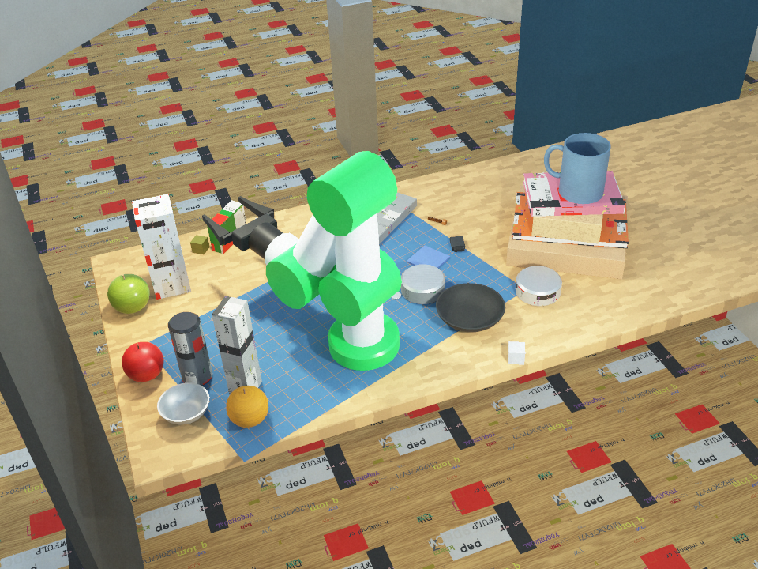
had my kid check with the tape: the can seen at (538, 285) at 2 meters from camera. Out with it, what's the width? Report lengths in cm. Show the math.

Depth ≈ 200.0 cm (your figure)
Edge pixels: (515, 282), (561, 289)
Span in pixels = √((561 - 515)² + (289 - 282)²) = 47 px
Focal length ≈ 860 px
True span = depth × span in pixels / focal length = 200.0 × 47 / 860 = 10.9 cm
